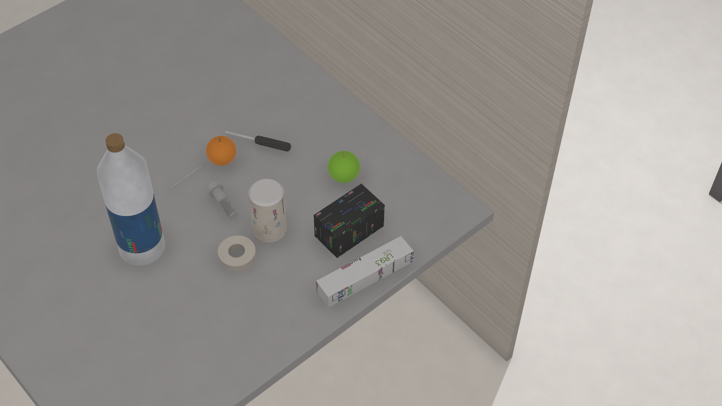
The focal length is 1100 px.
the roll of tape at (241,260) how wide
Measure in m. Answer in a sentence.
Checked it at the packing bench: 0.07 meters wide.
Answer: The roll of tape at (241,260) measures 0.07 meters across.
